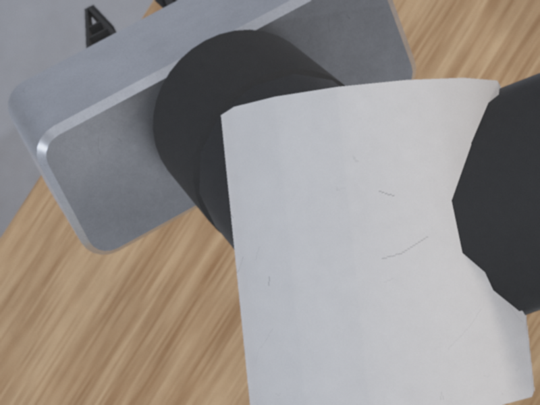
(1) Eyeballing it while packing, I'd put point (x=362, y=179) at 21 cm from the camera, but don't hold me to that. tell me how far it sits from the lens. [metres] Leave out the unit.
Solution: 0.386
